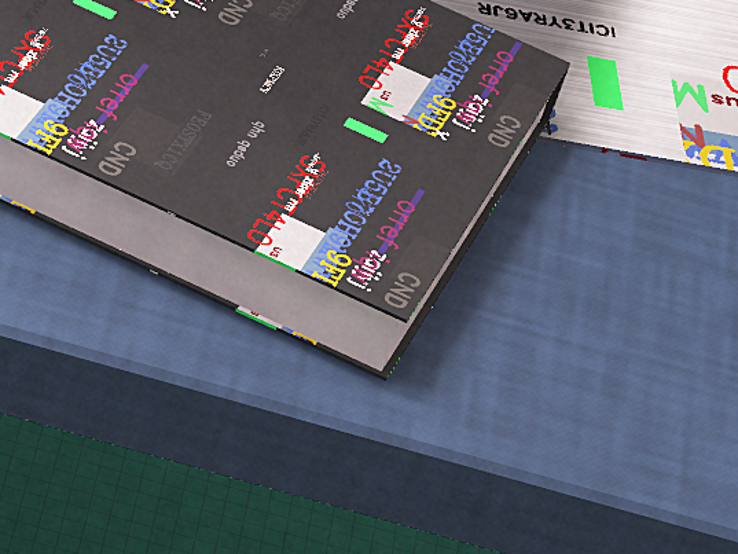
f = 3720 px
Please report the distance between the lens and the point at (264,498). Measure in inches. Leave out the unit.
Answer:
79.8
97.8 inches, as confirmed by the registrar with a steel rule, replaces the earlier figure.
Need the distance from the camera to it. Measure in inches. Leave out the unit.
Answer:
97.8
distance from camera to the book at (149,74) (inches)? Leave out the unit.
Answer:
45.9
